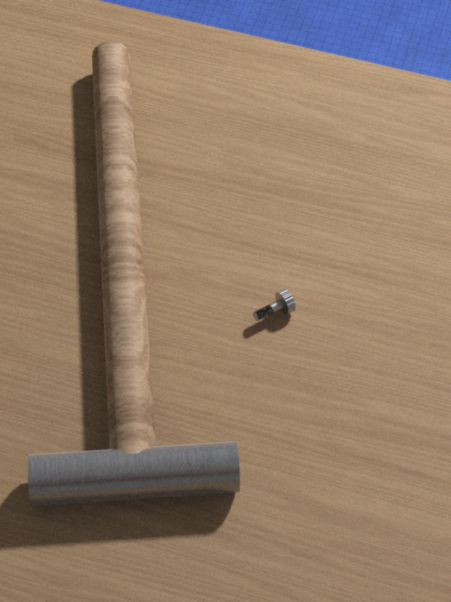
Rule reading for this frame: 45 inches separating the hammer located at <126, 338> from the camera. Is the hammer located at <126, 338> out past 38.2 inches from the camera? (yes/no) yes
